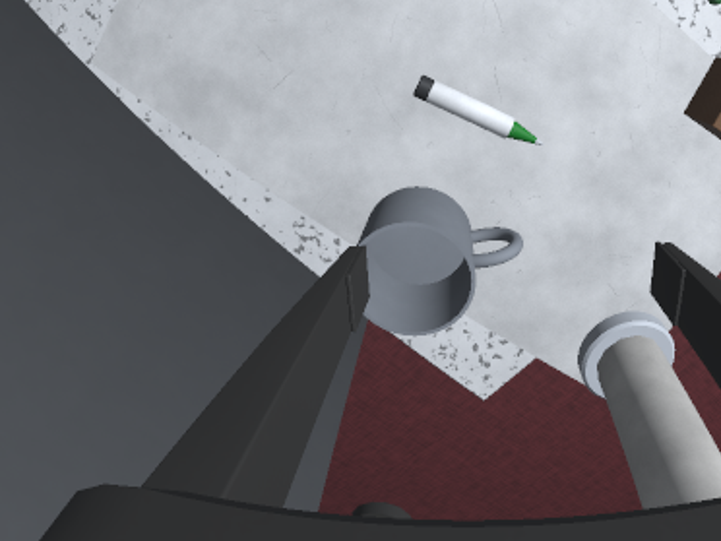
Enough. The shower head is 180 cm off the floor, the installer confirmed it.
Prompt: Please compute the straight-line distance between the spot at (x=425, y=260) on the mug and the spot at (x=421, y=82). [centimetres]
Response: 15 cm.

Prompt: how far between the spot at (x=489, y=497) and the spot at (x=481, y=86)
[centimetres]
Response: 133 cm.

